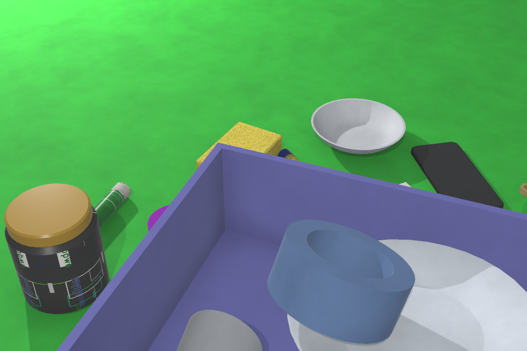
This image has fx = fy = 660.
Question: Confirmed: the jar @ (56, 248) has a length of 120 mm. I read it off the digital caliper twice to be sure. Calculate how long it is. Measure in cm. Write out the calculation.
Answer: True size = 12.0 cm (your figure)
So the length is 12.0 cm.
